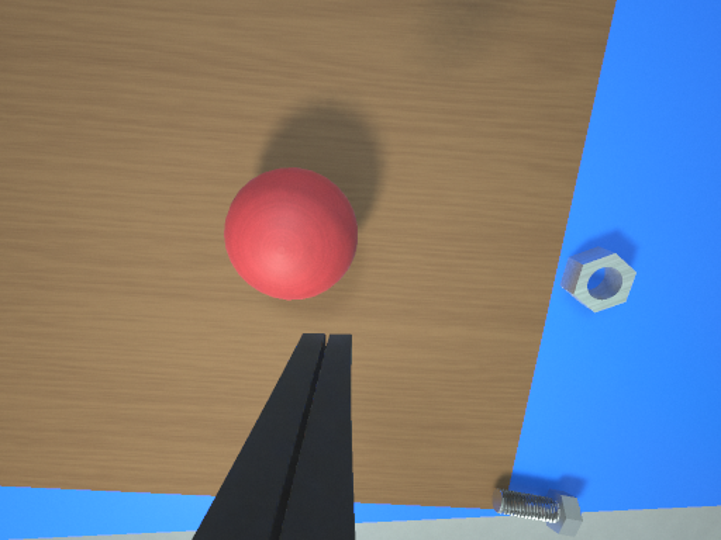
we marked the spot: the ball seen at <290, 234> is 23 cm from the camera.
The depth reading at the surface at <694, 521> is 201 cm.
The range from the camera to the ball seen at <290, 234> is 23 cm.
